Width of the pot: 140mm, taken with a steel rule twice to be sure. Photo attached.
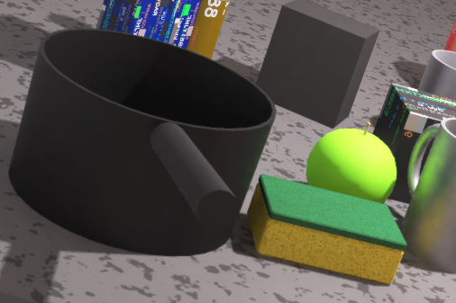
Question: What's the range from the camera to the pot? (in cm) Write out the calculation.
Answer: True span ≈ 14.0 cm (given)
Endpoints: (25, 108), (250, 180)
Apparent span = sqrt((250 - 25)^2 + (180 - 108)^2) = 236 px
Focal length ≈ 1250 px
Depth = focal length * true span / apparent span = 1250 * 14.0 / 236 = 74.2 cm
